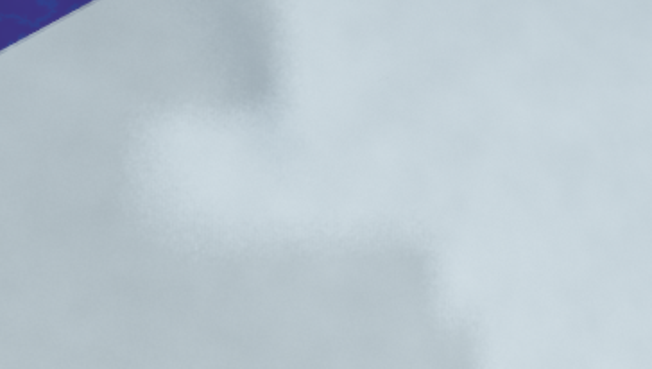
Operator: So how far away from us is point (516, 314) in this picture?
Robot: 32.3 cm.
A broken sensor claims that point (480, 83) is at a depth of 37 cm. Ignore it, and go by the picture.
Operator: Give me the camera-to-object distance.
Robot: 36 cm.
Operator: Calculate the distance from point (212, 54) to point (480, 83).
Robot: 10 cm.
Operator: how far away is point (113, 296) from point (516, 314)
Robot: 13 cm.
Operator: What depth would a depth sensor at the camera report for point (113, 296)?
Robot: 27.2 cm.
